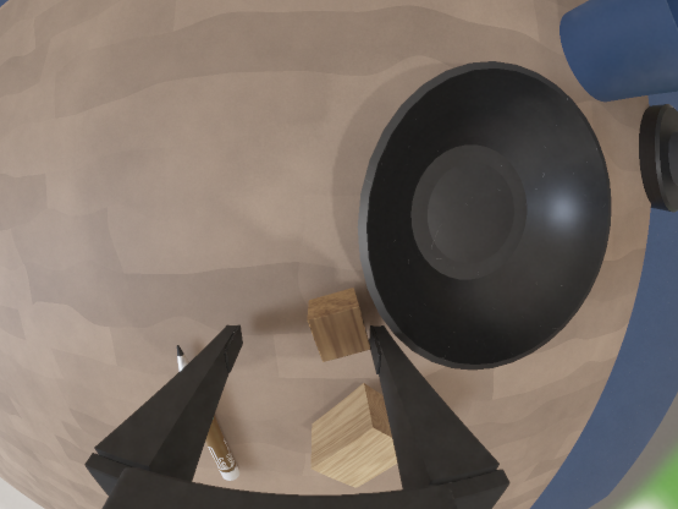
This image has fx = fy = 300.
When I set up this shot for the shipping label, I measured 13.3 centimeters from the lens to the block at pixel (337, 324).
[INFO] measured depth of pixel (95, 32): 10.6 centimeters
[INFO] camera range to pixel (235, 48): 12 centimeters
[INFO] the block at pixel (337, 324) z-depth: 13.3 centimeters
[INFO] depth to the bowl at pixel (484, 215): 14.5 centimeters
